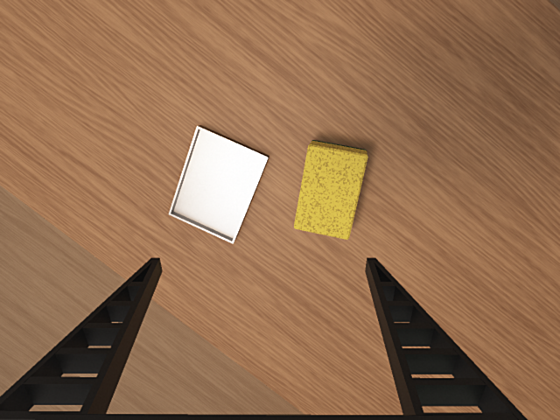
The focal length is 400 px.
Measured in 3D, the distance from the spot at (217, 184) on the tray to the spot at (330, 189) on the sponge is 5.8 inches.
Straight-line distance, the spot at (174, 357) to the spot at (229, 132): 46.1 inches.
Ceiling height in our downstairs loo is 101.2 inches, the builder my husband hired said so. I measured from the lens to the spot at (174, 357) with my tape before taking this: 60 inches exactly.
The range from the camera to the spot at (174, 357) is 60 inches.
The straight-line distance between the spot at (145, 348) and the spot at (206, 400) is 12.4 inches.
